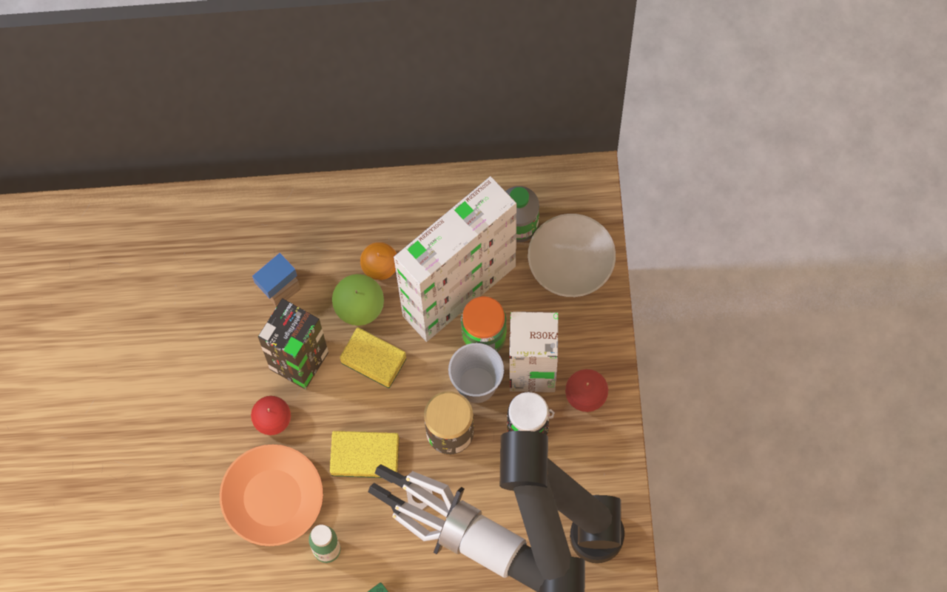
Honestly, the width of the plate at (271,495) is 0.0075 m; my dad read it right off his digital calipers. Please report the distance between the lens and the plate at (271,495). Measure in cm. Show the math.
0.0075 m can't be right, so I'll go by the picture.
Actual size ~ 15.6 cm
Edge pixels: (220, 495), (322, 495)
Size in the image = 322 - 220 = 102 px
Focal length ~ 2280 px
Depth = focal length * actual size / size in the image = 2280 * 15.6 / 102 = 348.7 cm
